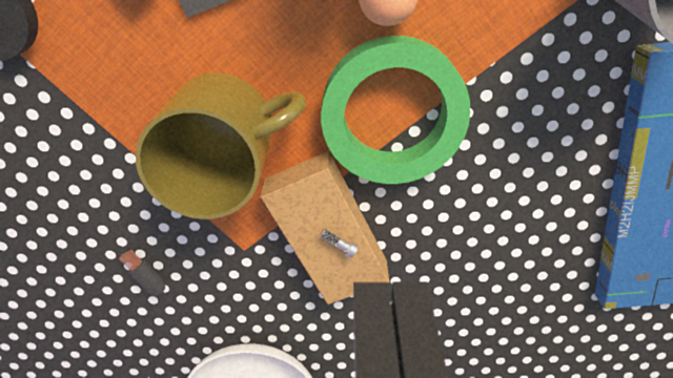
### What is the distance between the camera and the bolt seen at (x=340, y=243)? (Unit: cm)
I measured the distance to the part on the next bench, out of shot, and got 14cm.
41.4

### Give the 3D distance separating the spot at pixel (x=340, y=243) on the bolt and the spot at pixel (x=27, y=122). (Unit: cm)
26.5

